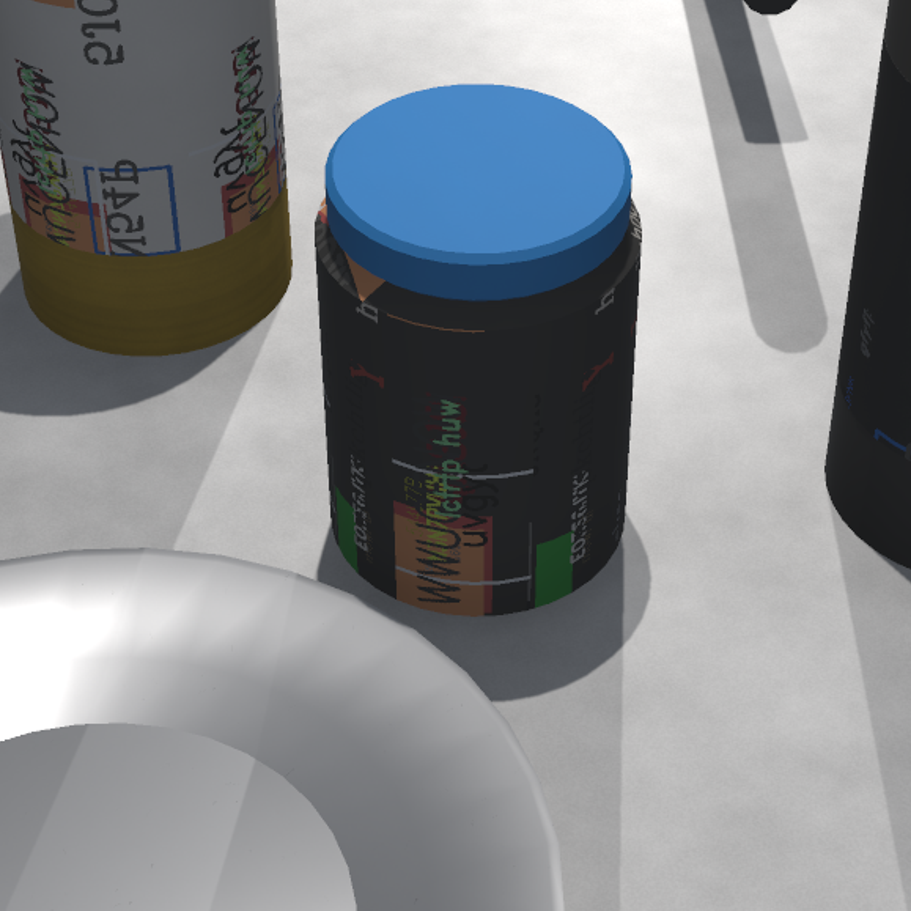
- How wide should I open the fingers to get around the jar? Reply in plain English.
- The true width of the jar is 8.3 cm.
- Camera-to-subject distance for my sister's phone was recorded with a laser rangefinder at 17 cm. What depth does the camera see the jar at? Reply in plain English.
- The jar sits 57.3 cm from the camera.
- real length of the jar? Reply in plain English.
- Along its longest axis, the jar measures 14.6 cm.
